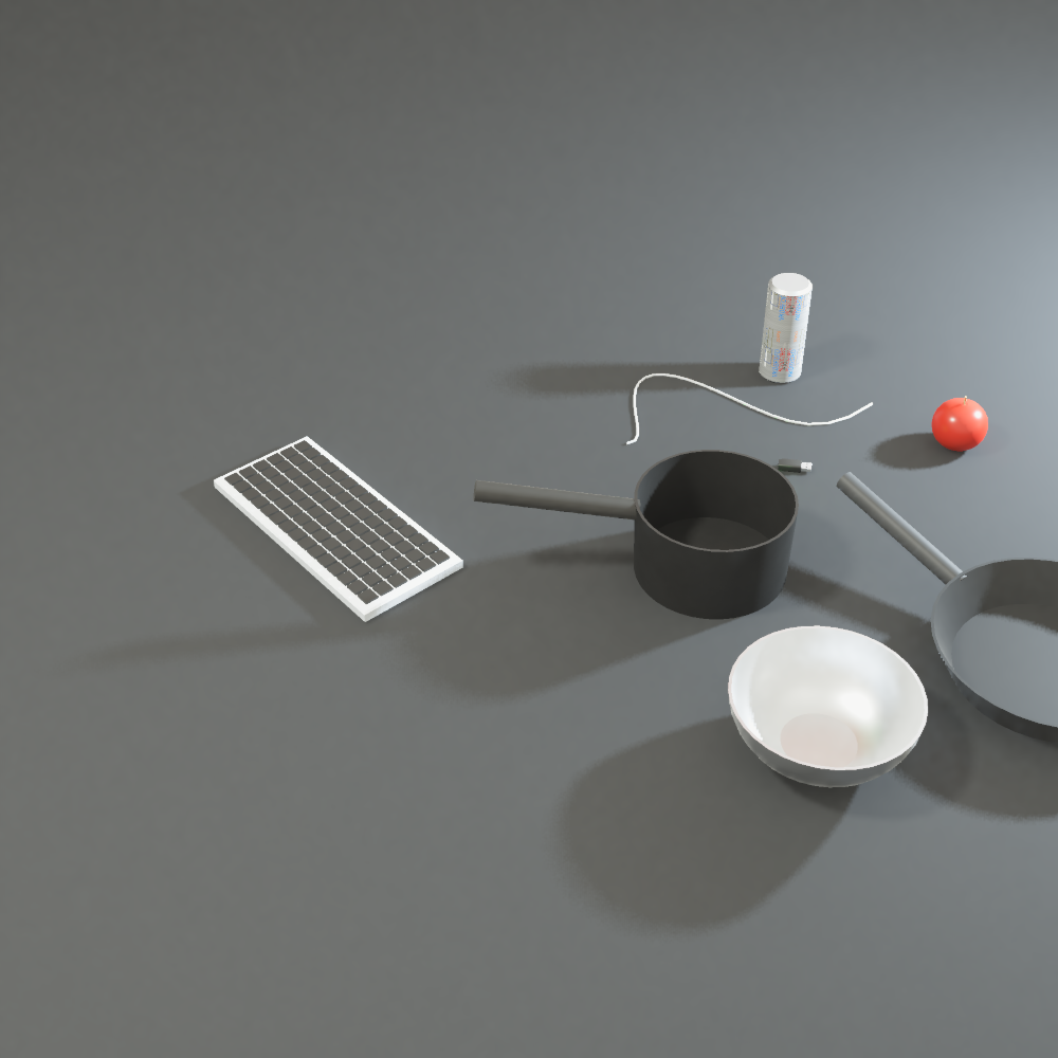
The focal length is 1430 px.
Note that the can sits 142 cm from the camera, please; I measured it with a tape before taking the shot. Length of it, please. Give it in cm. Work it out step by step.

Distance ≈ 142.0 cm, as given
Edges: (777, 382), (791, 273)
Size in the image = √((791 - 777)² + (382 - 273)²) = 110 px
True size = distance × size in the image / focal length = 142.0 × 110 / 1430 = 10.9 cm
